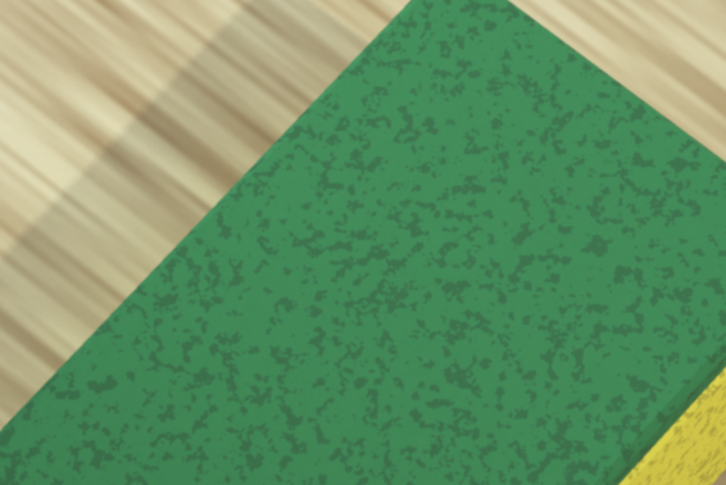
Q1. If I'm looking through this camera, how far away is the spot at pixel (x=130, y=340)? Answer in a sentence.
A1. The spot at pixel (x=130, y=340) sits 78.4 cm from the camera.

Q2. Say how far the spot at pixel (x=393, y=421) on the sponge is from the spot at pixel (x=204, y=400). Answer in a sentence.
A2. From the spot at pixel (x=393, y=421) on the sponge to the spot at pixel (x=204, y=400) it is 2.3 cm.

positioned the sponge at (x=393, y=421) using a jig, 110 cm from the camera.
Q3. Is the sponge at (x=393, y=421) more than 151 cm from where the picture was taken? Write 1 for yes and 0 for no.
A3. 0

